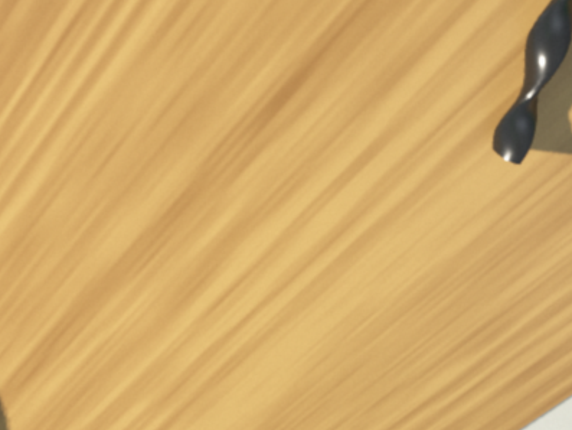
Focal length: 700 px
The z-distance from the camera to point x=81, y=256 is 23 centimetres.
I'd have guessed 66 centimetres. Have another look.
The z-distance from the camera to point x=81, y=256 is 23 centimetres.
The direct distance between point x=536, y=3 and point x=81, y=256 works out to 16 centimetres.
